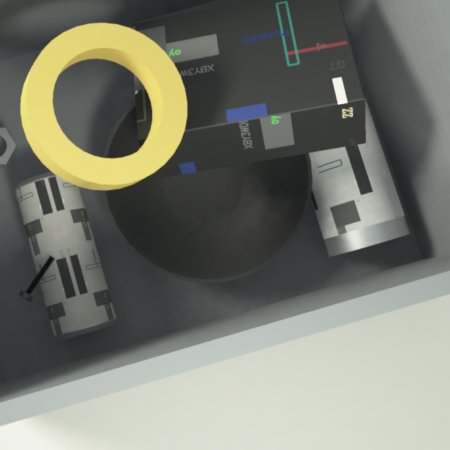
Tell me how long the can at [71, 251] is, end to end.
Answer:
0.133 m
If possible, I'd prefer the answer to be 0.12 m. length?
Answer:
0.133 m
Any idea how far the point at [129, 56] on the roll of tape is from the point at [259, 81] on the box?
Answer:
0.098 m
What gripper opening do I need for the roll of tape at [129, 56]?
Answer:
0.11 m
